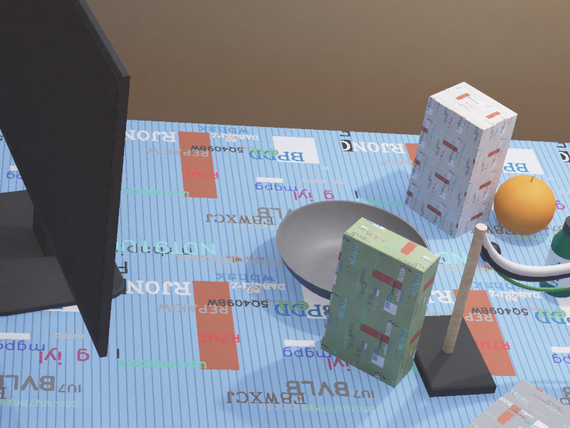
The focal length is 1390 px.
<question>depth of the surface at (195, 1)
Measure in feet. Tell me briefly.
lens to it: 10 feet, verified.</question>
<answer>The stated value is 10 feet.</answer>
